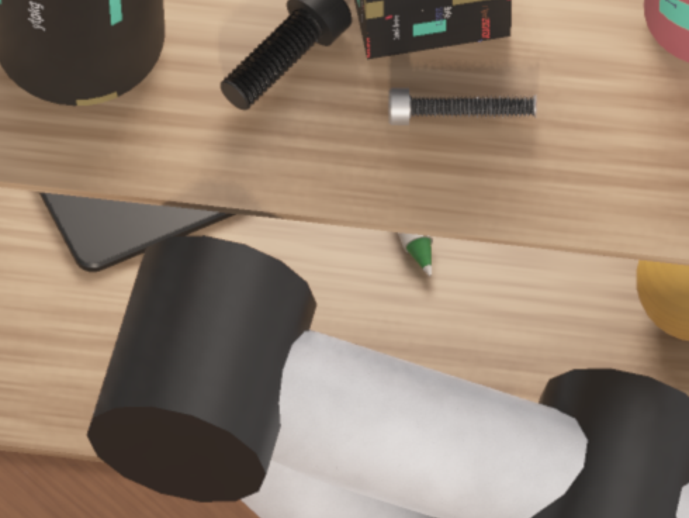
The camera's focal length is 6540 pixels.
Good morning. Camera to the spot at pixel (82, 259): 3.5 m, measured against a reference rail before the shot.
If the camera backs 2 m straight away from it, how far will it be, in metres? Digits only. 5.5
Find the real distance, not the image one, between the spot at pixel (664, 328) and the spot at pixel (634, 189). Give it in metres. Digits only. 0.26
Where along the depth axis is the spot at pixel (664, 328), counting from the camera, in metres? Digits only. 3.45
